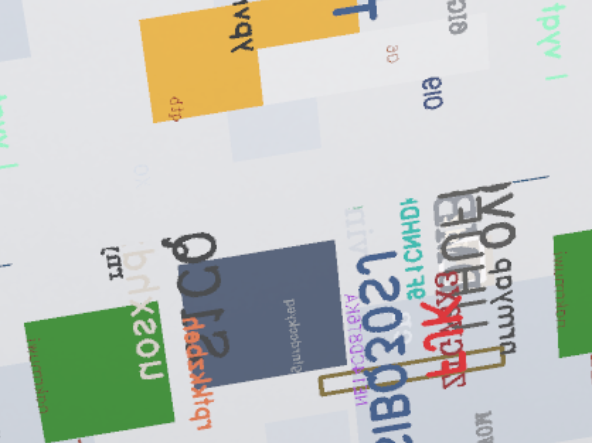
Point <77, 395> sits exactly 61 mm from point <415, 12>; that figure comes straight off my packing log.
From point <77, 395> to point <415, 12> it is 61 mm.
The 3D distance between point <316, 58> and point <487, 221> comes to 30 mm.
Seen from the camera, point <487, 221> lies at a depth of 282 mm.
